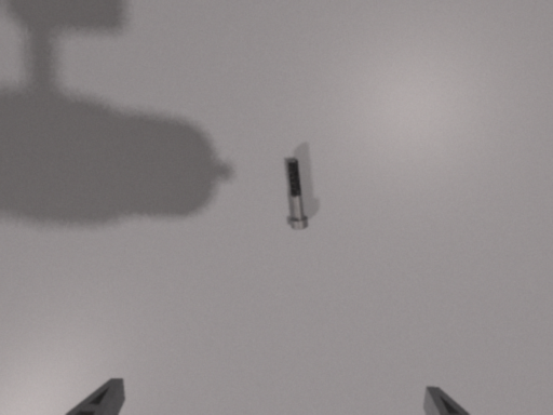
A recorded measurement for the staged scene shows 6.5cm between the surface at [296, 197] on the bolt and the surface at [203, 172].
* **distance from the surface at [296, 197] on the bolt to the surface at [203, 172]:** 6.5cm
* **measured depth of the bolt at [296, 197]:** 29.1cm
